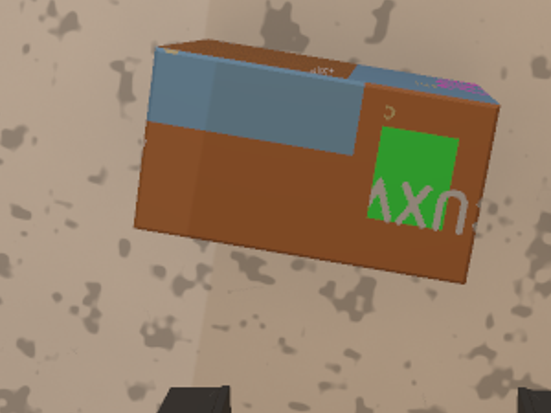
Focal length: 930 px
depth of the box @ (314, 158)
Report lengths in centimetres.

Somewhere near 18.8 centimetres.

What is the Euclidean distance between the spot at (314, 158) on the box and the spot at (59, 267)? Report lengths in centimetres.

Close to 10.1 centimetres.

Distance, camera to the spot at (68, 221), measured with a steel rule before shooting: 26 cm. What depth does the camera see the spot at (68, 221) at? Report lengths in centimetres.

26 centimetres, going by the figure you gave.

